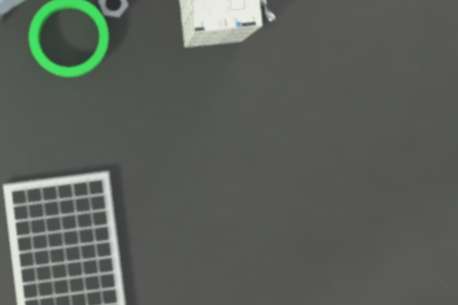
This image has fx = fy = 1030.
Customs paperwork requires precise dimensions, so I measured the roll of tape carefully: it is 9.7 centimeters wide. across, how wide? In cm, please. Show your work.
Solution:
Physical size = 9.7 cm (from the question)
Answer: 9.7 cm
